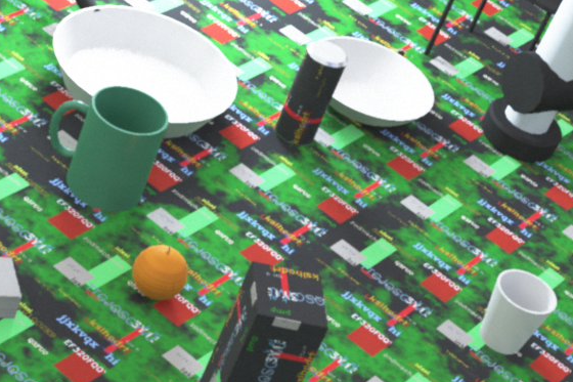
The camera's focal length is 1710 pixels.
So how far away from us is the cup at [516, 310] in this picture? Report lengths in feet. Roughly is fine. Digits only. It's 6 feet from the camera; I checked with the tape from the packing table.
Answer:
6
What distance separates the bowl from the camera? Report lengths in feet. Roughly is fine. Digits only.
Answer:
7
